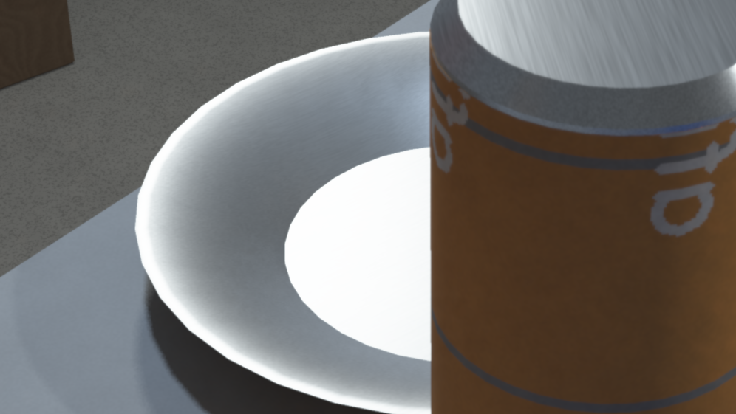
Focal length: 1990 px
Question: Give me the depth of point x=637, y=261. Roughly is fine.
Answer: ~11 in

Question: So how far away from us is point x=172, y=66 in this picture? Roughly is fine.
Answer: ~85 in

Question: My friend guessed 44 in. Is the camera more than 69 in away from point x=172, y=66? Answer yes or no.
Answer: Yes

